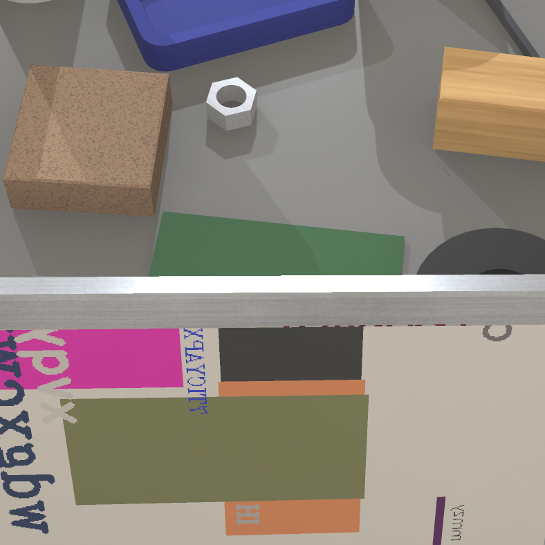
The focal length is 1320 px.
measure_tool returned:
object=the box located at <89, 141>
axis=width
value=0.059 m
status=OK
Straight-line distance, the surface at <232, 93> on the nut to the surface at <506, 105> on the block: 0.119 m.
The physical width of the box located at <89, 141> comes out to 0.059 m.
